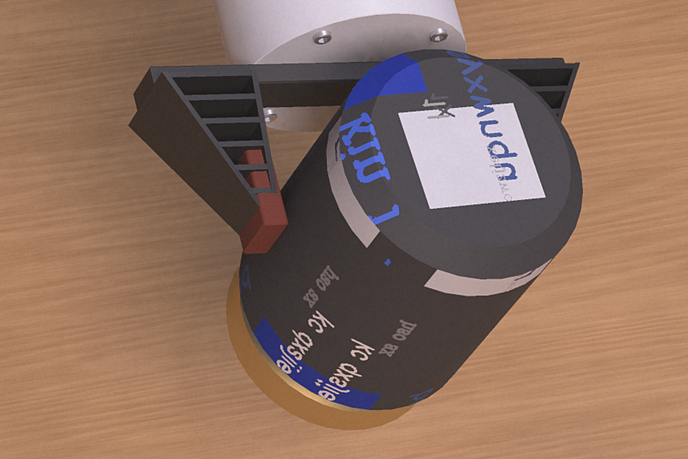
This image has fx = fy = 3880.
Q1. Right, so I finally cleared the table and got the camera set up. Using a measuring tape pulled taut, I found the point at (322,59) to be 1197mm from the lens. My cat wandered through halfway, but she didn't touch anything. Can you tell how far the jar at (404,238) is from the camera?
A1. 1120mm

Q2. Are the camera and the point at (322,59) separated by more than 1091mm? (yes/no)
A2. Yes

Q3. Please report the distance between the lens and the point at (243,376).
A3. 1407mm

